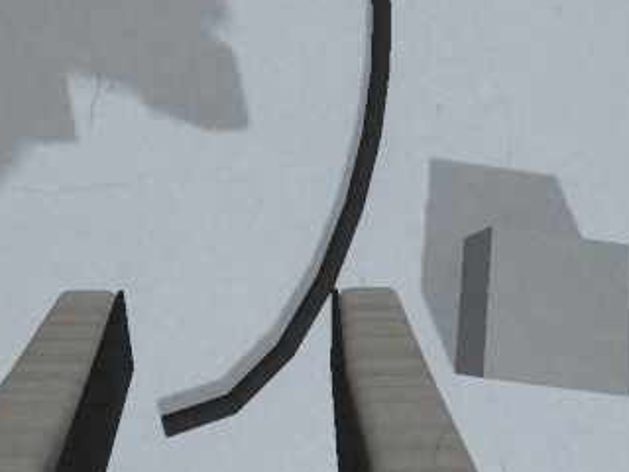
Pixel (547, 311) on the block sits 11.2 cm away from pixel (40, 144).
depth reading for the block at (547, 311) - 14.9 cm
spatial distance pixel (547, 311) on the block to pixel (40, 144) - 11.2 cm
